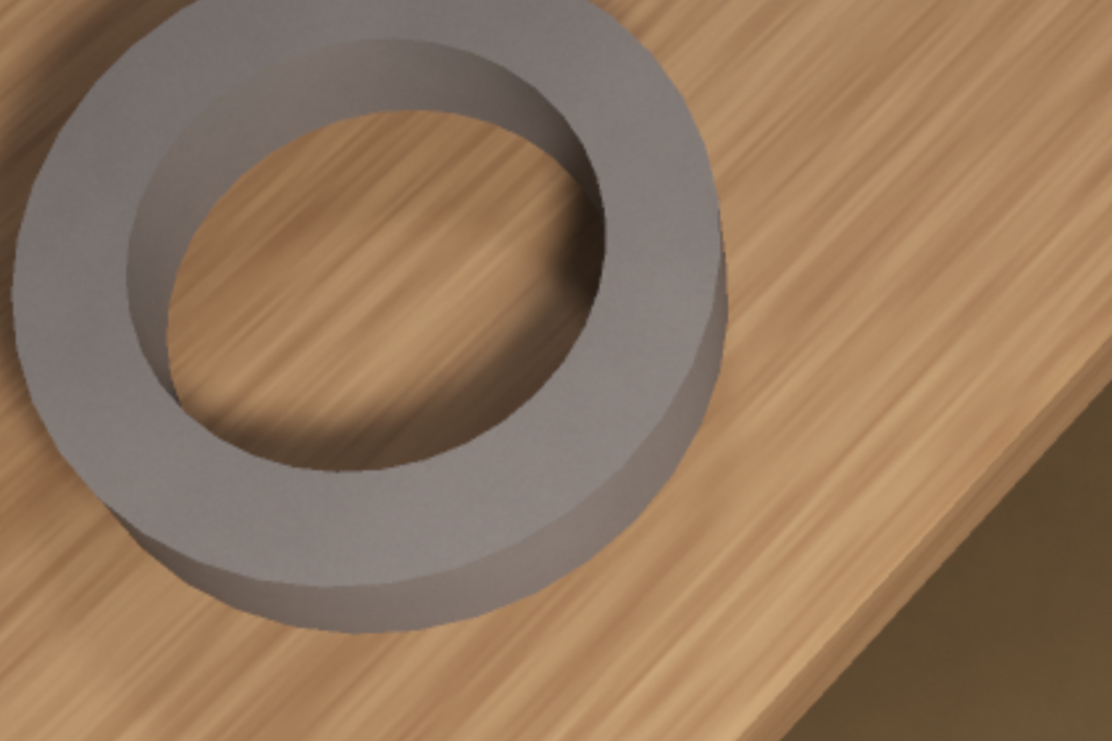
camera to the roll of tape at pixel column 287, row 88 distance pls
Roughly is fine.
Around 39 centimeters.
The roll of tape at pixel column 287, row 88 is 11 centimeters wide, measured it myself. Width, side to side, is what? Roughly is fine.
11 centimeters.
